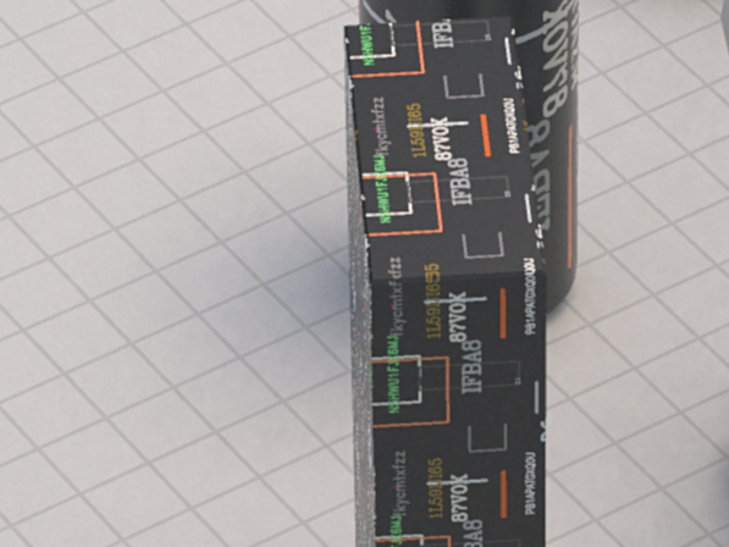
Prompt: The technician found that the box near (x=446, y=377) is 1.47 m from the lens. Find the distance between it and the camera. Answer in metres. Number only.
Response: 1.47

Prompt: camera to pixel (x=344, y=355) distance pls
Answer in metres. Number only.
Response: 1.69

